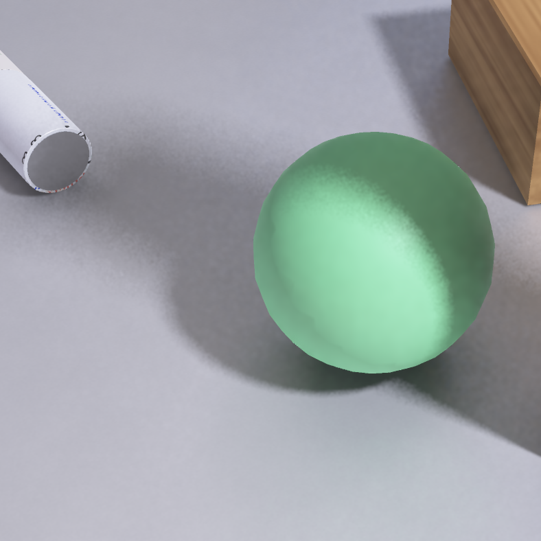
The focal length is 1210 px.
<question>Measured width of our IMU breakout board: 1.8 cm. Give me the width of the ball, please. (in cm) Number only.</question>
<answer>5.4</answer>
